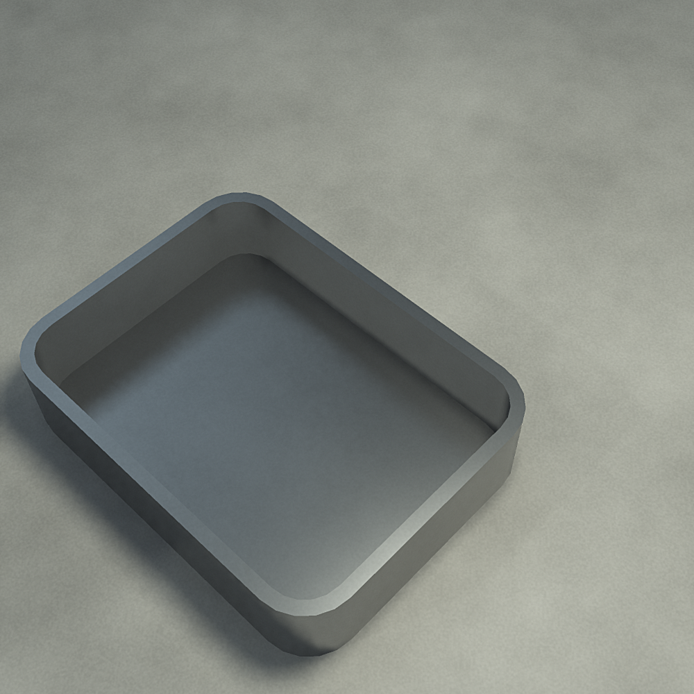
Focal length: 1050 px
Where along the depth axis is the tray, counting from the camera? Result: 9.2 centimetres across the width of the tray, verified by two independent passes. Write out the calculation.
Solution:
Physical size ≈ 9.2 cm (your figure)
Opposite edges: (130, 255), (436, 552)
Size in pixels = √((436 - 130)² + (552 - 255)²) = 426 px
Depth = focal length × physical size / size in pixels = 1050 × 9.2 / 426 = 22.7 cm
